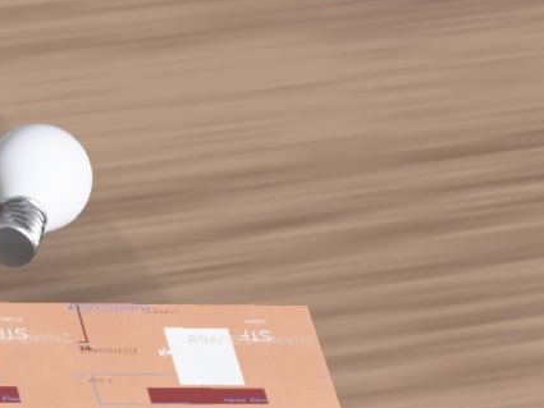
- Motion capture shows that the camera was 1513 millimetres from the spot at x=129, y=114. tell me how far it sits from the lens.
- 1513 millimetres
